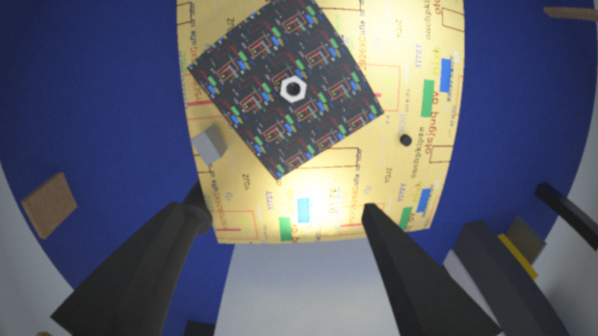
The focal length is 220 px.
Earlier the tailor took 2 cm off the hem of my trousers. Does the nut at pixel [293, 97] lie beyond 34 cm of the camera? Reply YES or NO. NO
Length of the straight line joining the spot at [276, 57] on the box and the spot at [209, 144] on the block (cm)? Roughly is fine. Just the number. 18
